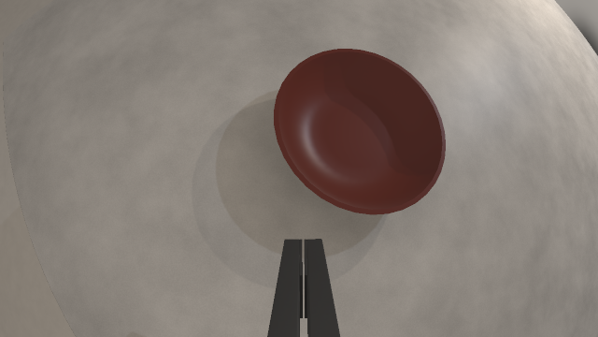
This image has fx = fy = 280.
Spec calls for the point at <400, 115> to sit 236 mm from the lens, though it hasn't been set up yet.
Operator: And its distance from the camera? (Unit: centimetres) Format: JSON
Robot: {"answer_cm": 19.4}
